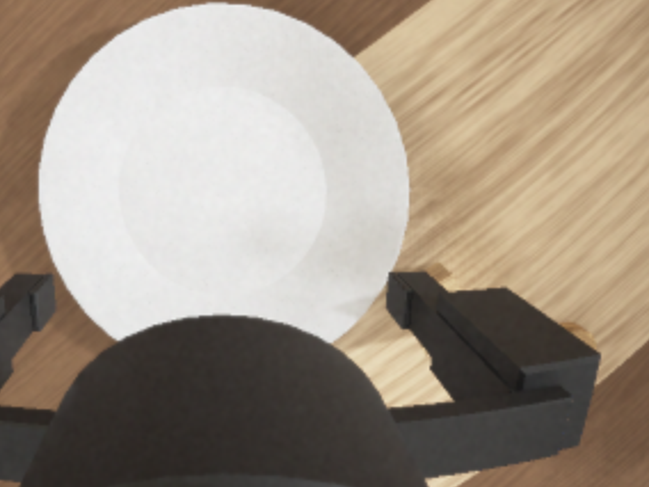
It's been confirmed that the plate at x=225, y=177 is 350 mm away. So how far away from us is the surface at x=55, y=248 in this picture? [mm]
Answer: 336
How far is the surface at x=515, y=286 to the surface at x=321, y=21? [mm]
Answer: 215
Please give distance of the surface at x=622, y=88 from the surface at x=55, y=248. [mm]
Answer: 394
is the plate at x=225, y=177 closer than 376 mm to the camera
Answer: Yes.
